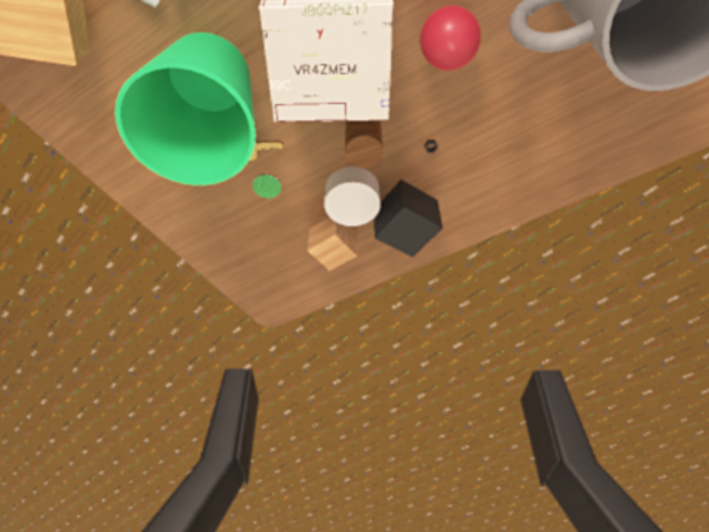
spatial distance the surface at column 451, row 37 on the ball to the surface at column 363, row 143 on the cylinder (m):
0.092
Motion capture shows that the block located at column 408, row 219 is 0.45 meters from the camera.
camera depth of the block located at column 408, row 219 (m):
0.45
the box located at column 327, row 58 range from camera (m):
0.32
